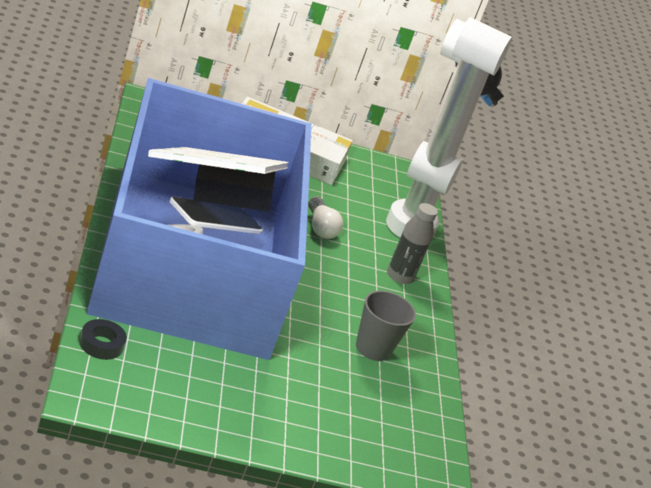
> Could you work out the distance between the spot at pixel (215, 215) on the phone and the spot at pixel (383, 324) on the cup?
0.29 metres
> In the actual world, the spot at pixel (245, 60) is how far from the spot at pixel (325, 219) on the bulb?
0.51 metres
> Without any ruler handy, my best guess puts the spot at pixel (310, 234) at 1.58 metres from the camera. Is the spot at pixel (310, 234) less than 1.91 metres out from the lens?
no
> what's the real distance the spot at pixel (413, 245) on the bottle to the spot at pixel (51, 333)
1.2 metres
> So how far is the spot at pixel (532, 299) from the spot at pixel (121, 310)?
2.06 metres
